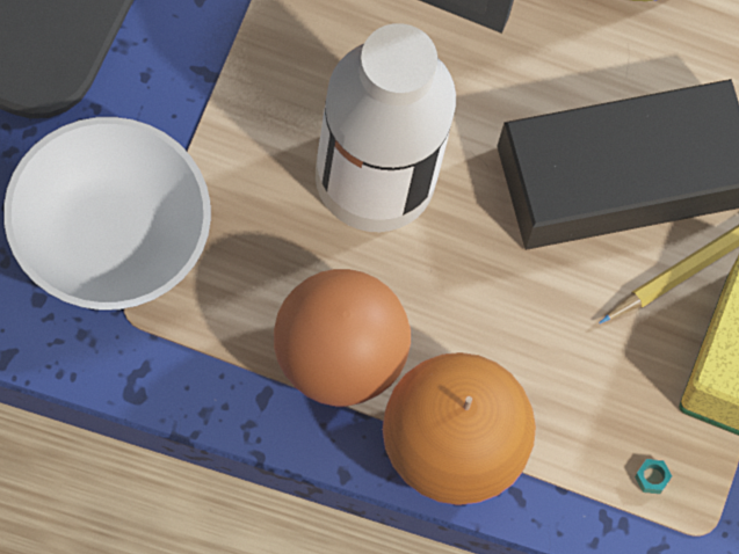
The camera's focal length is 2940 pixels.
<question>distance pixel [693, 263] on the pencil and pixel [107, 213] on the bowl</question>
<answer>Pixel [693, 263] on the pencil and pixel [107, 213] on the bowl are 0.25 metres apart.</answer>
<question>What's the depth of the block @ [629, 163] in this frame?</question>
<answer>The camera sees the block @ [629, 163] at a depth of 1.25 metres.</answer>
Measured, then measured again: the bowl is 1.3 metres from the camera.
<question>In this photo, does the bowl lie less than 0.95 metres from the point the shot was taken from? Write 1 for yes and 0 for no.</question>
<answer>0</answer>
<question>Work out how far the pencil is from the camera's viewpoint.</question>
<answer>The pencil is at a depth of 1.29 metres.</answer>
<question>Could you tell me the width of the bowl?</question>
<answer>The true width of the bowl is 0.09 metres.</answer>
